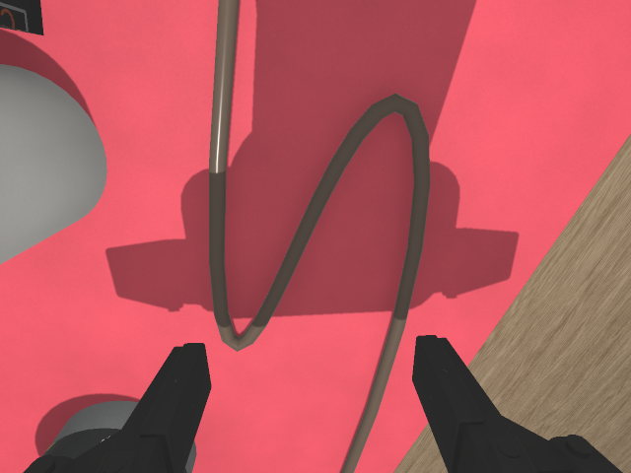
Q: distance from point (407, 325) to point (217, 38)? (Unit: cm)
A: Point (407, 325) and point (217, 38) are 13.6cm apart.
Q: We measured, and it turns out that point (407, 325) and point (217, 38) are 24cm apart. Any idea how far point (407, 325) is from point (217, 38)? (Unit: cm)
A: The straight-line distance between point (407, 325) and point (217, 38) is 24cm.
